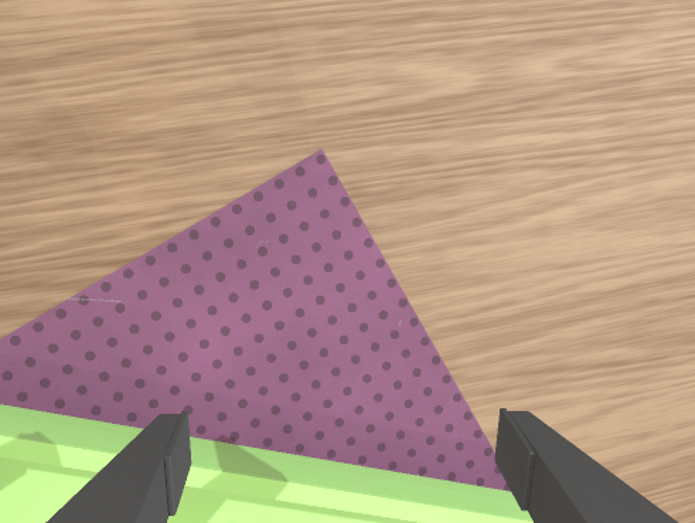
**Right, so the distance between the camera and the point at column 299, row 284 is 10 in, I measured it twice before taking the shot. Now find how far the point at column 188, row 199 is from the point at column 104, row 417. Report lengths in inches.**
4.1 in

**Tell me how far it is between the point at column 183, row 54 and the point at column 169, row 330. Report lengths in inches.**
4.8 in

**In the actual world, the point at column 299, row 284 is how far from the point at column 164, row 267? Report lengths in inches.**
2.4 in

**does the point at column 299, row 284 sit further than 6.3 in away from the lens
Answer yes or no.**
yes

